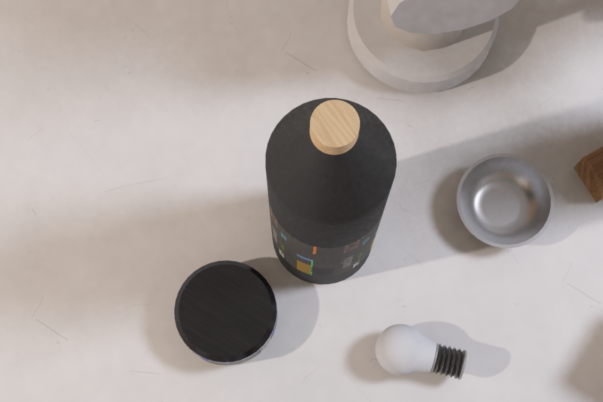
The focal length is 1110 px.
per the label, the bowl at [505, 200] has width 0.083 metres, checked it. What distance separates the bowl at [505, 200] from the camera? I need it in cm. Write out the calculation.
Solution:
Real size ≈ 8.3 cm (given)
Edges: (456, 200), (553, 200)
Size in pixels = 553 - 456 = 97 px
Distance from the camera = focal length · real size / size in pixels = 1110 · 8.3 / 97 = 95.0 cm
